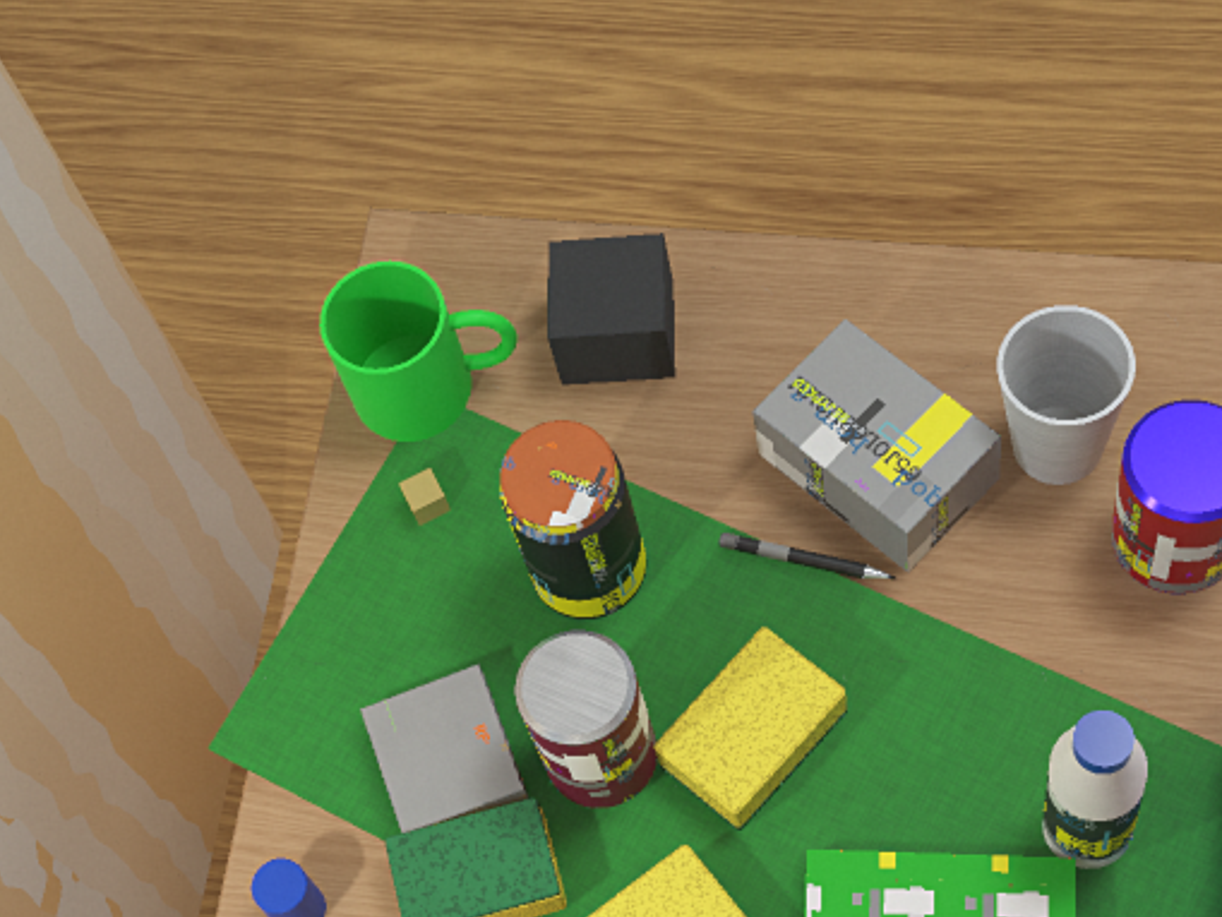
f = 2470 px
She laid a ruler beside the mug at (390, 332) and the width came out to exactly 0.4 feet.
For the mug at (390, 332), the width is 0.4 feet.
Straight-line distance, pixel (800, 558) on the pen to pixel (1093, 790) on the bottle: 1 foot.
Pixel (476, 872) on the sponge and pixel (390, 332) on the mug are 1.4 feet apart.
